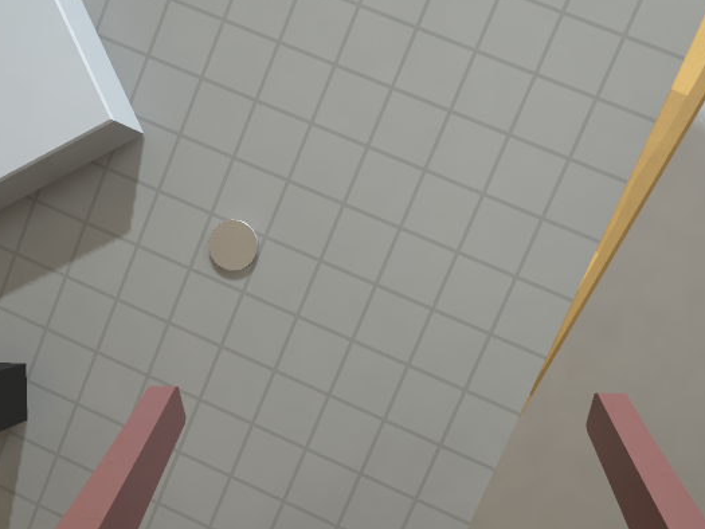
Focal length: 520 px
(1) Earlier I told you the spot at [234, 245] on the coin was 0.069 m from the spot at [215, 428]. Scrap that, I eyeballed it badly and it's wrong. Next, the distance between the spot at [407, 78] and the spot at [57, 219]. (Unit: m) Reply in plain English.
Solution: Approximately 0.142 m.
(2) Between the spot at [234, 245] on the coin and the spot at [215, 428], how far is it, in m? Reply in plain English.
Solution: Around 0.07 m.
